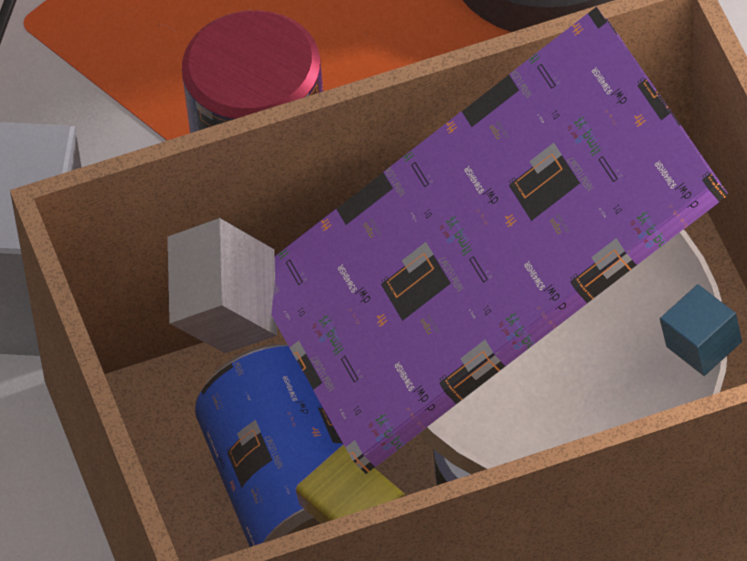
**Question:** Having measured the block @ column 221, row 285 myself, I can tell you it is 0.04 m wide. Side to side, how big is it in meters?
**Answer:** 0.04 m.

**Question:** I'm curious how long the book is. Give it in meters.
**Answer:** Around 0.16 m.

